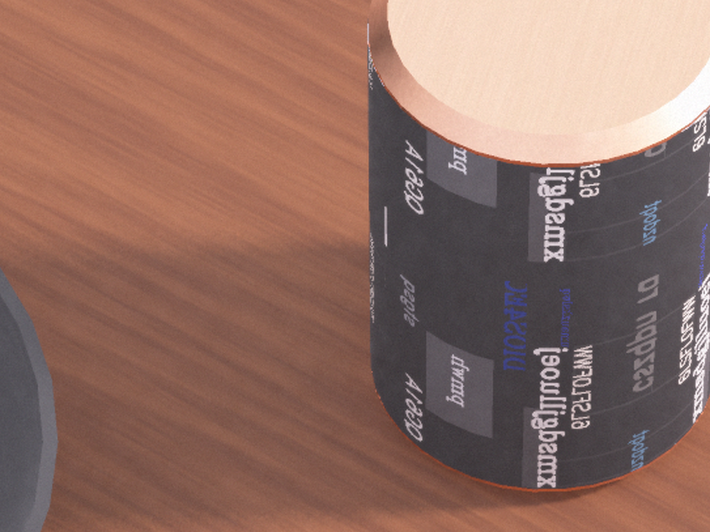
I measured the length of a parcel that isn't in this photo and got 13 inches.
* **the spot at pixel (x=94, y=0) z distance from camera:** 45.7 inches
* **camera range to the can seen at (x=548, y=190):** 38.9 inches
